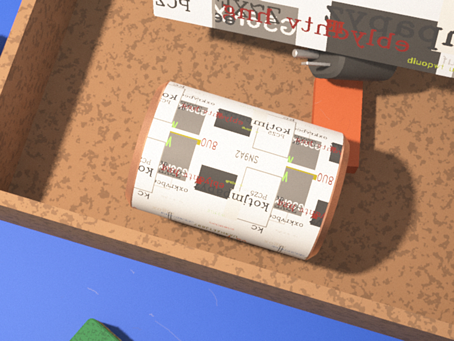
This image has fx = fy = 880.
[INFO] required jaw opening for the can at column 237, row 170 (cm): 7.2
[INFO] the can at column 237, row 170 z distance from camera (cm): 45.6
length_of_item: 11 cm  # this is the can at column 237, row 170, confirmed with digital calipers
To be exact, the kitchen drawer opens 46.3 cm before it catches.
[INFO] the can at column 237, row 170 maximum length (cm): 11
